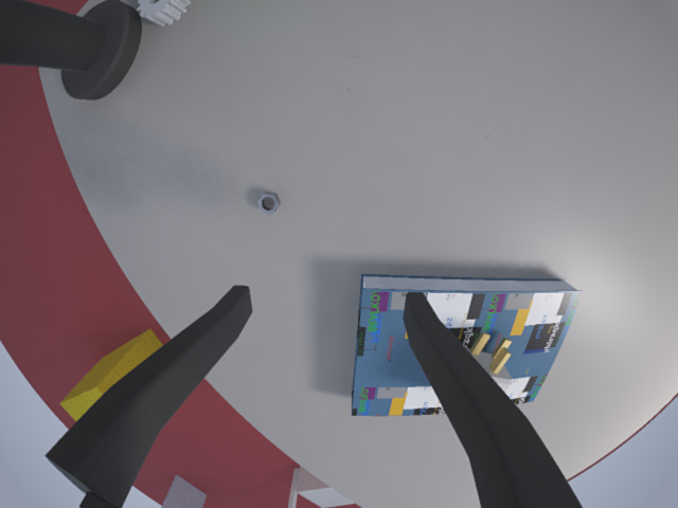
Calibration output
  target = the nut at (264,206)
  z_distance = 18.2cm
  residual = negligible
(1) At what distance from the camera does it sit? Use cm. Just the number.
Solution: 18.2
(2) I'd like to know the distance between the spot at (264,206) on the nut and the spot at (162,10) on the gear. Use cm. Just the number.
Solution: 16.1
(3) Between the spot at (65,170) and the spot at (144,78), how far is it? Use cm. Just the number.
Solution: 160.8
